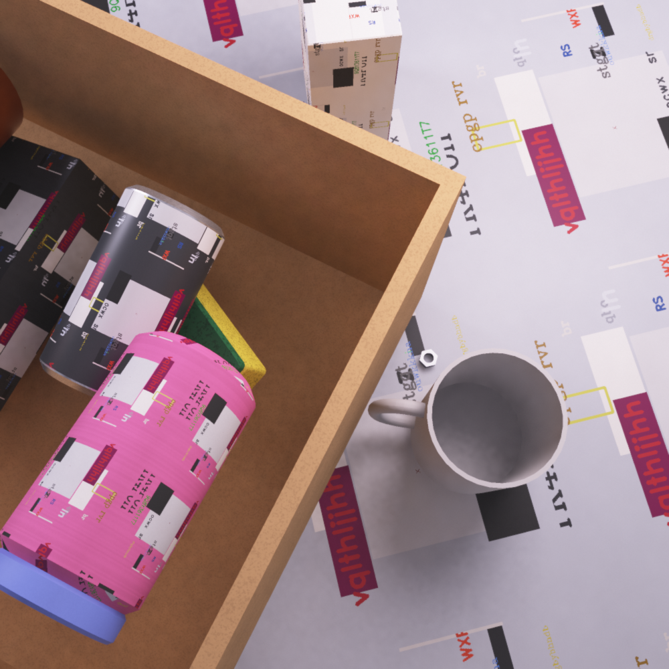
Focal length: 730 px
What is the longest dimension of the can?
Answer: Maybe 12 cm.
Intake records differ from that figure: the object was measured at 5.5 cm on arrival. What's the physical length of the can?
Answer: 5.5 cm, going by the figure you gave.
